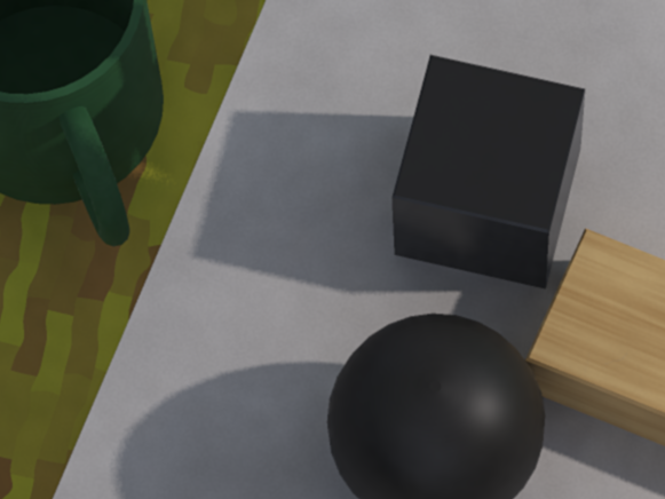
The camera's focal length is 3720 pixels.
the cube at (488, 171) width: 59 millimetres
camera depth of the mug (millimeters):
1633
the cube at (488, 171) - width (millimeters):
59
